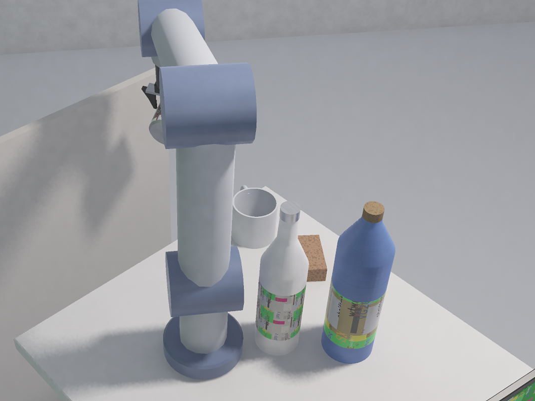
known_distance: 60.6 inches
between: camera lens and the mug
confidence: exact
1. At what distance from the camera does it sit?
60.6 inches
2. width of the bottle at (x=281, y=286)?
3.1 inches
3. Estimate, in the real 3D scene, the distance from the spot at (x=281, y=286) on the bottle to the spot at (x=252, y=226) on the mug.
11.6 inches
